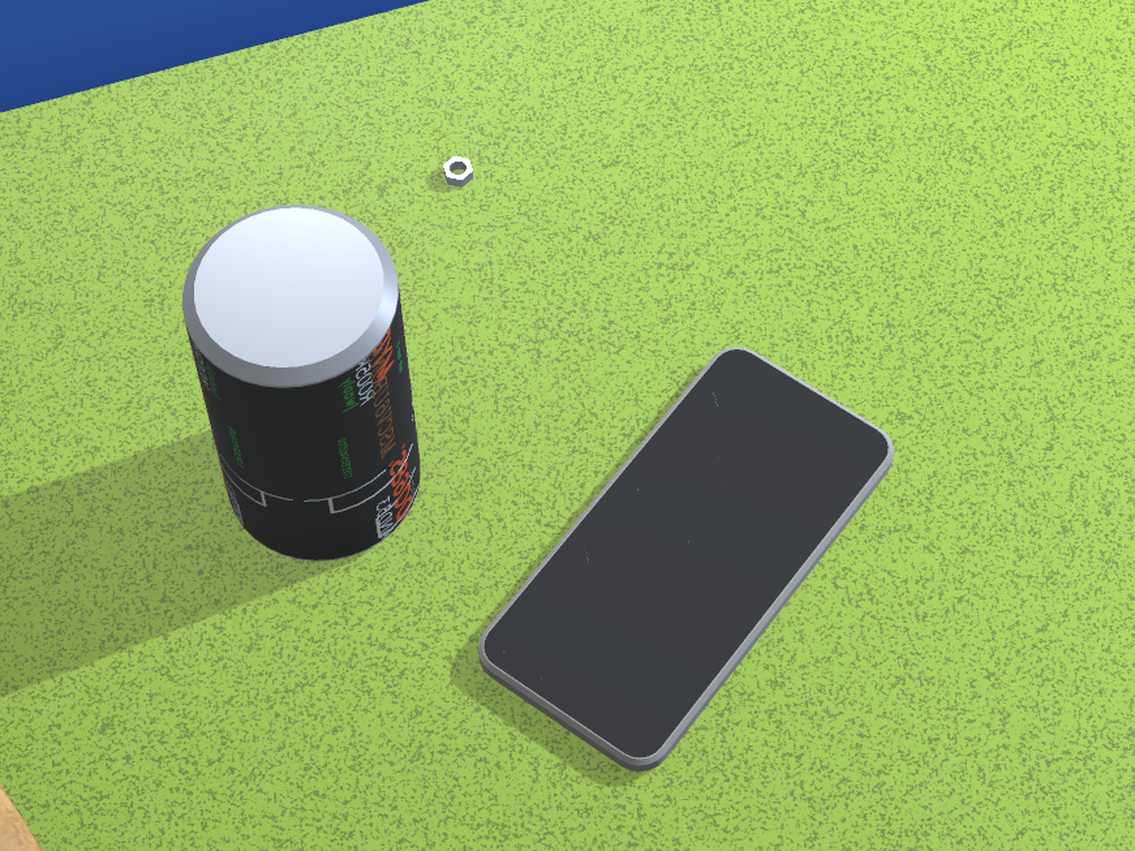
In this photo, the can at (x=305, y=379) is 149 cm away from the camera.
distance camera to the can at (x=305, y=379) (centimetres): 149
